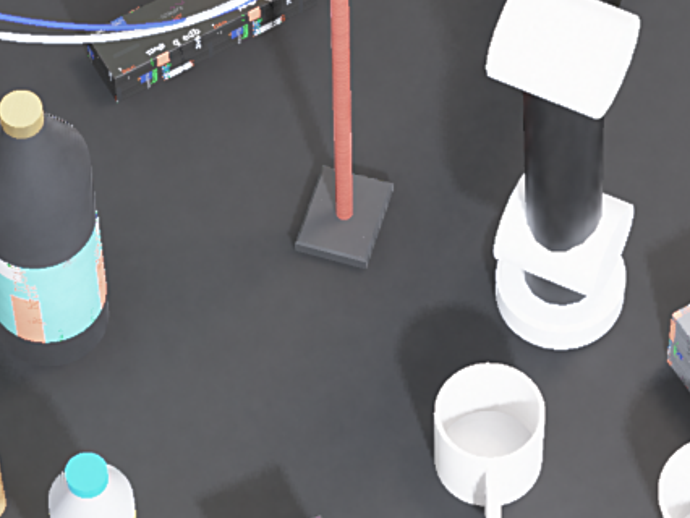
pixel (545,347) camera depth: 3.32 m.
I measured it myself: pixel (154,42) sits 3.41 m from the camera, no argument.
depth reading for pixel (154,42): 3.41 m.
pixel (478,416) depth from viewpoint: 3.29 m.
